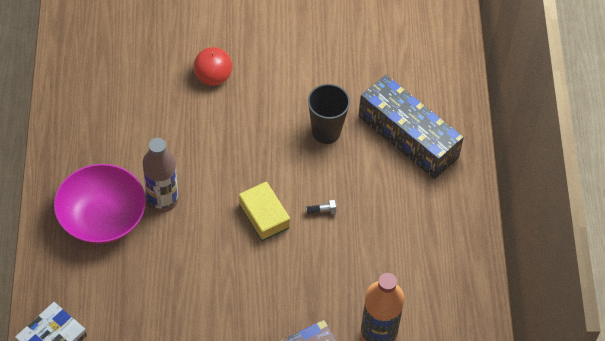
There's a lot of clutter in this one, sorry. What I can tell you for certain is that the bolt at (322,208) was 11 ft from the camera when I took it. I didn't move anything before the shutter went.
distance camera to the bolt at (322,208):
11 ft.
